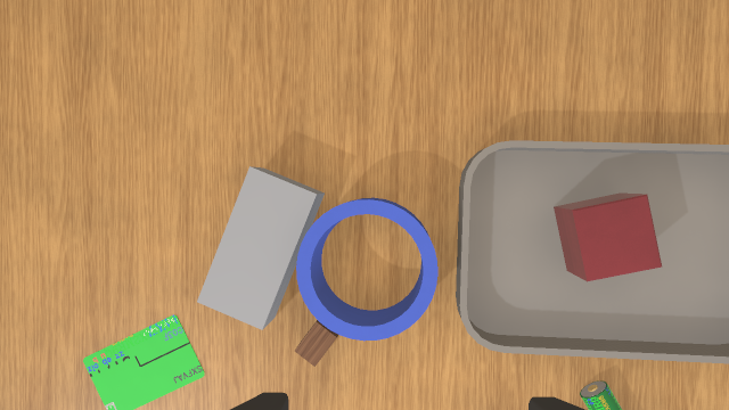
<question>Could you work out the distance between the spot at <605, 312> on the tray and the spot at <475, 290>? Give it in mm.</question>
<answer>95 millimetres</answer>
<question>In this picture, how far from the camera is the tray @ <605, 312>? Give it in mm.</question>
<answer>405 millimetres</answer>
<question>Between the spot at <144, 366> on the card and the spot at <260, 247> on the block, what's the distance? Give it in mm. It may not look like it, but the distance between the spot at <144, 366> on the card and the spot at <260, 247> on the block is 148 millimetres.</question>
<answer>148 millimetres</answer>
